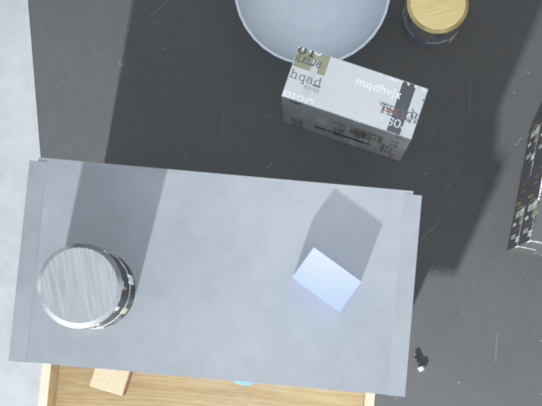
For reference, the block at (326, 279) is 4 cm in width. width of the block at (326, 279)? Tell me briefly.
The width across the block at (326, 279) works out to 4 cm.
